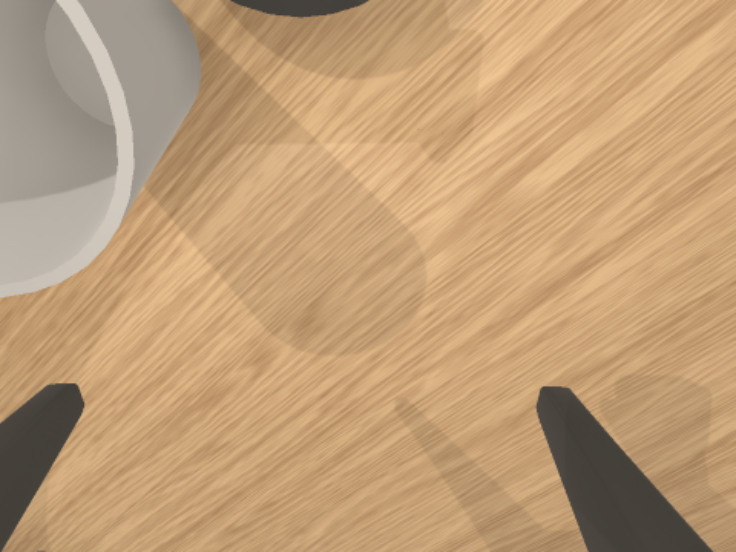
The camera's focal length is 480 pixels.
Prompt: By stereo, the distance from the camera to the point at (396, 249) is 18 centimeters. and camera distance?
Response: 18 centimeters

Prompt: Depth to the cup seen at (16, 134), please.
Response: 12.1 centimeters

